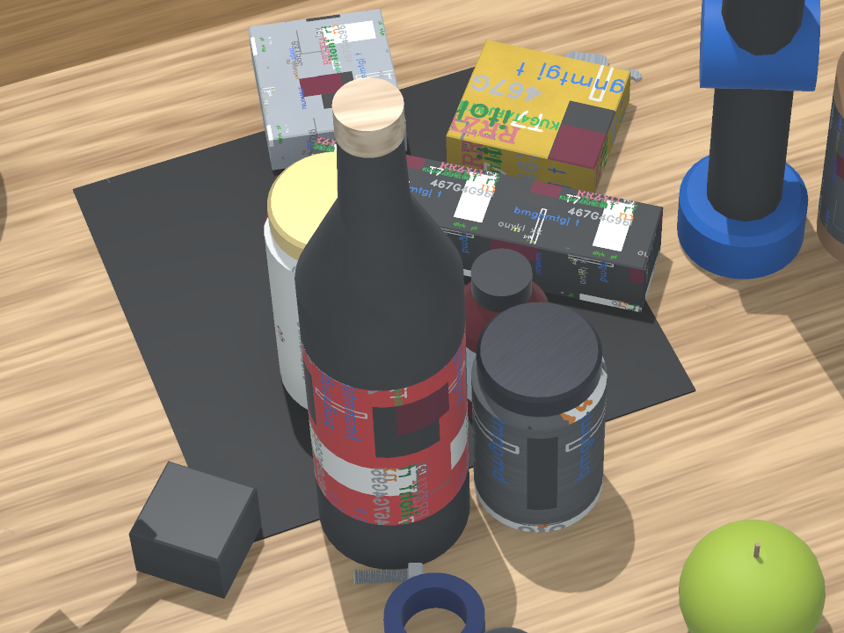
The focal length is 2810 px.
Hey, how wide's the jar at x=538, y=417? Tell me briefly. My estimate is 0.06 metres.
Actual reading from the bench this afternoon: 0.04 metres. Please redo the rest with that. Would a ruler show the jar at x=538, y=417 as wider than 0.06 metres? no
